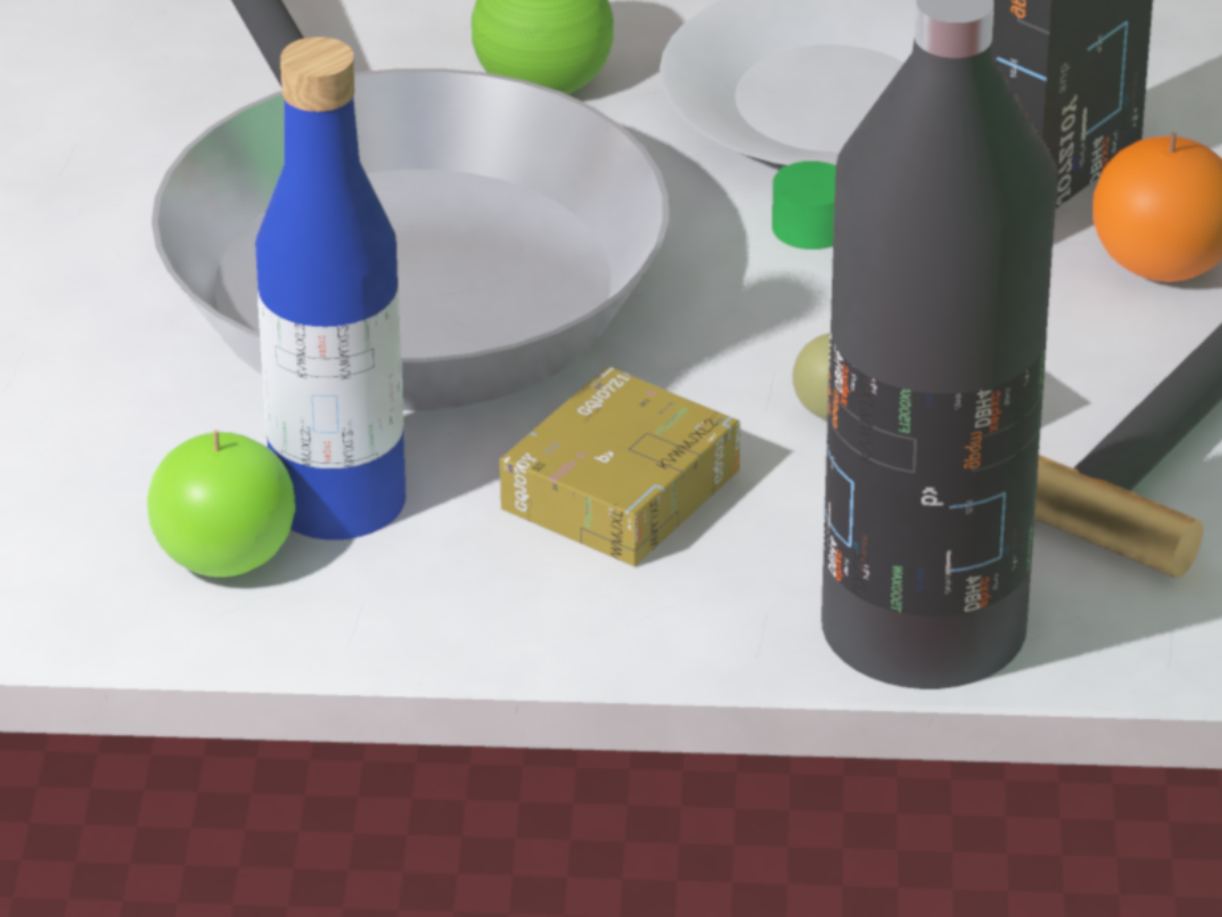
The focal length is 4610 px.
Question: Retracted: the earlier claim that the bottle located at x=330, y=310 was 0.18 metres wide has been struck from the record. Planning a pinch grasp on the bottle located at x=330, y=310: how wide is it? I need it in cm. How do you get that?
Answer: Distance ≈ 195.1 cm
Edges: (258, 291), (398, 285)
Size in pixels = √((398 − 258)² + (291 − 285)²) = 140 px
Real size = distance × size in pixels ÷ focal length = 195.1 × 140 ÷ 4610 = 5.9 cm
